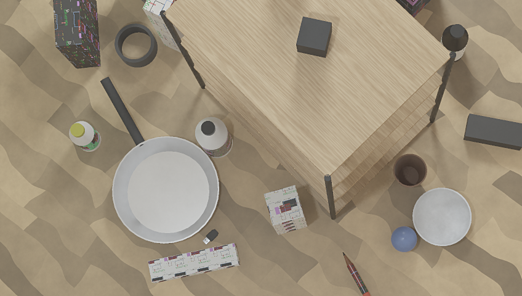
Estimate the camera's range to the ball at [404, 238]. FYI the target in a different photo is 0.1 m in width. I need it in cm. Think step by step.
True size ≈ 5.6 cm
Endpoints: (391, 239), (417, 239)
Apparent size = 417 − 391 = 26 px
Focal length ≈ 1200 px
Distance = focal length × true size / apparent size = 1200 × 5.6 / 26 = 258.5 cm
